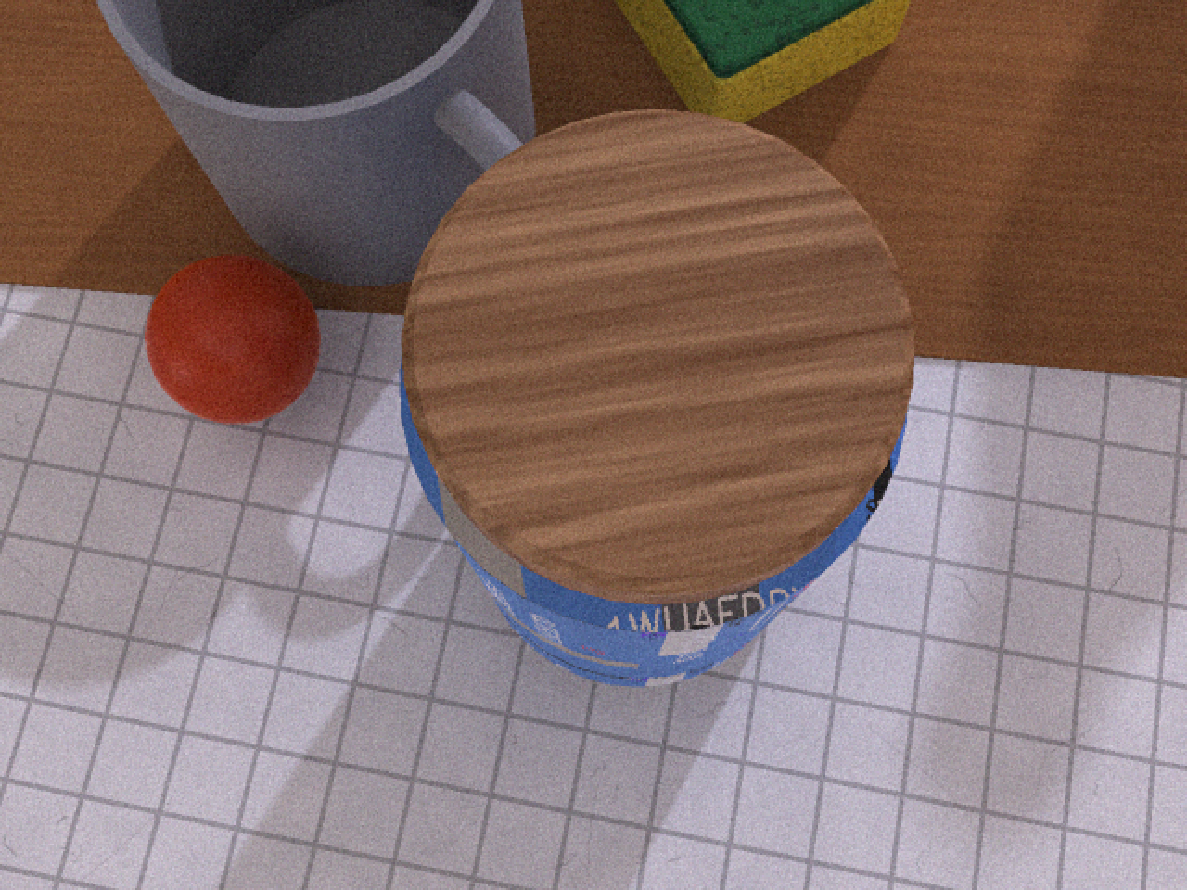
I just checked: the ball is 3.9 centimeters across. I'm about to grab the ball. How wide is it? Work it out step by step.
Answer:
True size = 3.9 cm (your figure)
No estimate is needed, so the answer is 3.9 cm.
